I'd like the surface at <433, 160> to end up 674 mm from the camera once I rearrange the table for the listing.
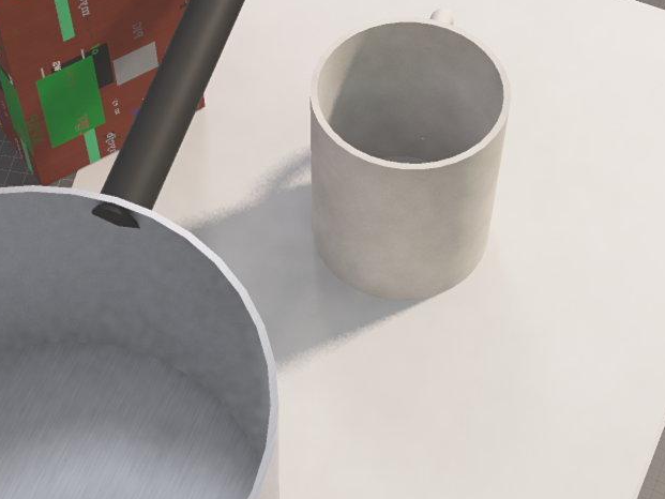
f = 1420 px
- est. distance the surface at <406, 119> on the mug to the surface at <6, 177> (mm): 203
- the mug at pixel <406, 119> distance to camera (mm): 694
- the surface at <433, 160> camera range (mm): 715
